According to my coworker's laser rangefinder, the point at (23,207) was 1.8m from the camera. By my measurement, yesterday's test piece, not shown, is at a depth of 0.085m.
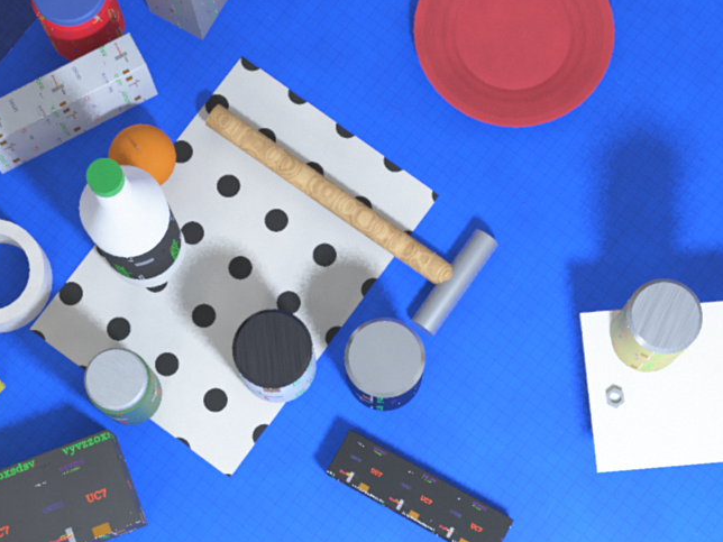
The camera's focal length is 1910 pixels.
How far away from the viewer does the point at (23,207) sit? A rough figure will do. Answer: 1.8m
